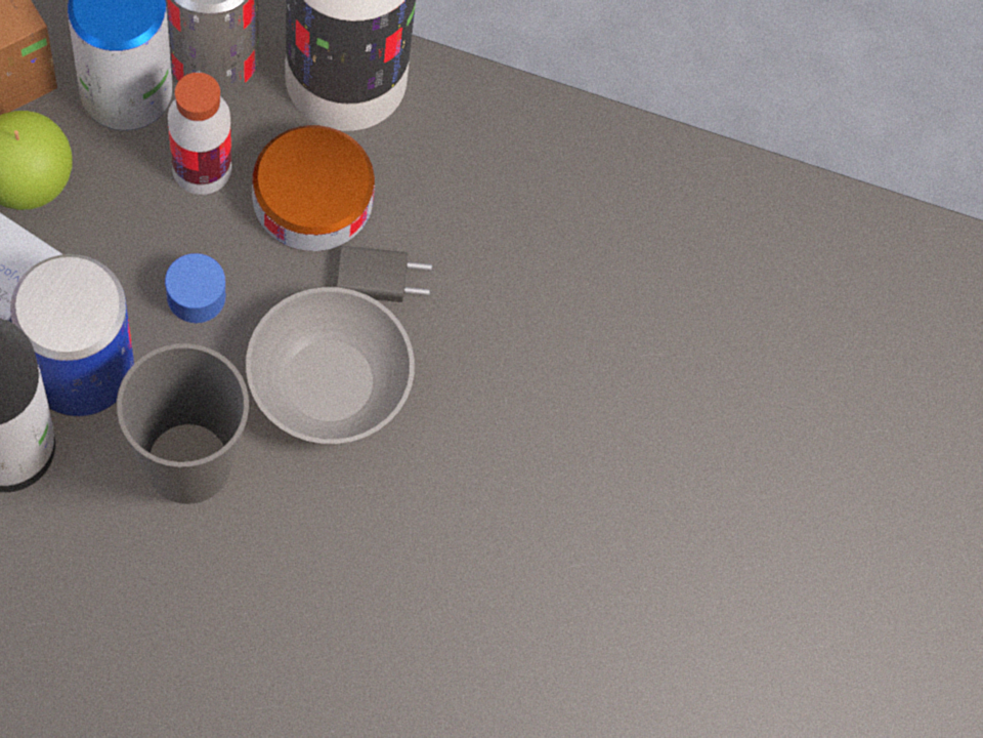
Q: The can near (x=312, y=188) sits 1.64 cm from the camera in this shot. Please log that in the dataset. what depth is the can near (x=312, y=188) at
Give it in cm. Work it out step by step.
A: 1.64 cm can't be right, so I'll go by the picture.
True size ≈ 8.4 cm
Edge pixels: (252, 188), (374, 188)
Size in pixels = 374 - 252 = 122 px
Focal length ≈ 2370 px
Depth = focal length × true size / size in pixels = 2370 × 8.4 / 122 = 163.2 cm
